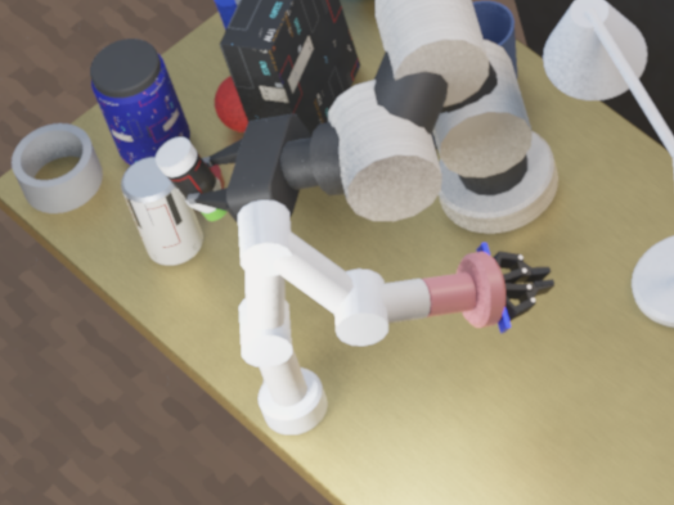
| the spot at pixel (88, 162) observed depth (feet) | 14.2 |
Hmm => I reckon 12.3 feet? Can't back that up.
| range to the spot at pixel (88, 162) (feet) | 14.2 |
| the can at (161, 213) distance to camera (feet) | 13.8 |
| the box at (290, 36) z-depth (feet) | 13.8 |
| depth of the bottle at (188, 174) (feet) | 13.5 |
